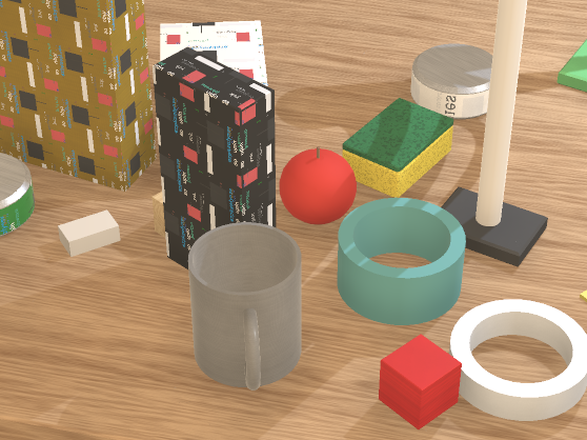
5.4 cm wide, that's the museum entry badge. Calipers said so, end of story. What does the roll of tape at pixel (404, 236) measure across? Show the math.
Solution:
Distance from the camera ≈ 104.8 cm
Endpoints: (337, 259), (462, 263)
Span in the image = sqrt((462 - 337)^2 + (263 - 259)^2) = 125 px
Focal length ≈ 1370 px
Actual span = distance from the camera * span in the image / focal length = 104.8 * 125 / 1370 = 9.6 cm
